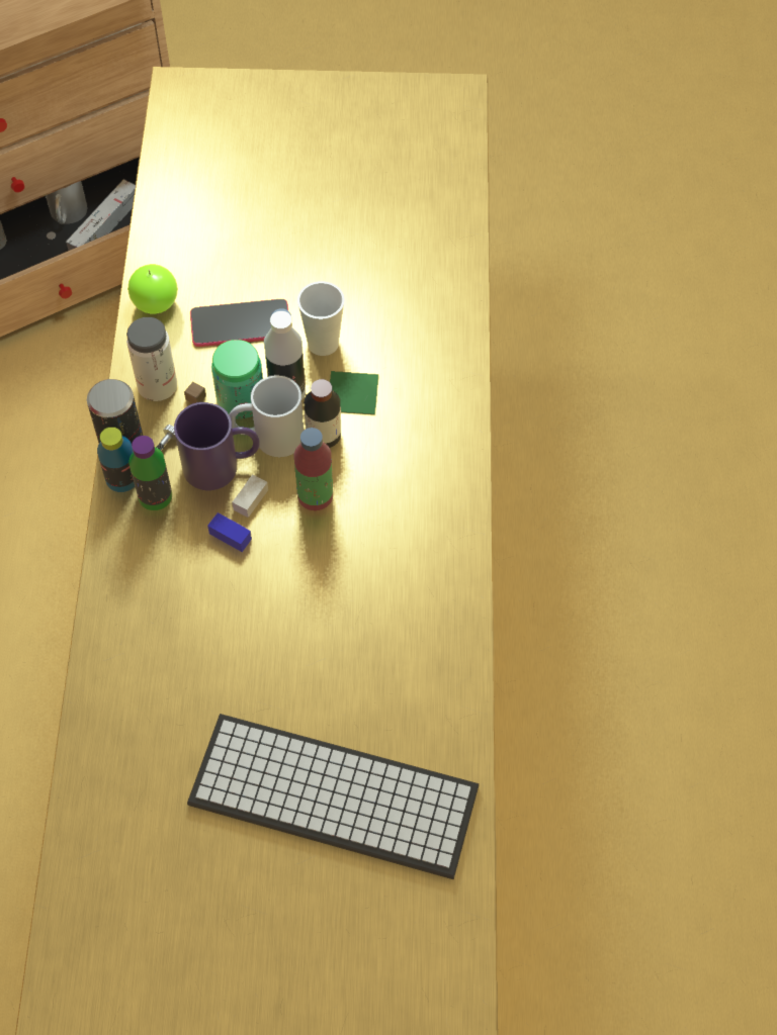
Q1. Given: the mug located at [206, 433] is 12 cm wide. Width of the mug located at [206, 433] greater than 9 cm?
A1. yes

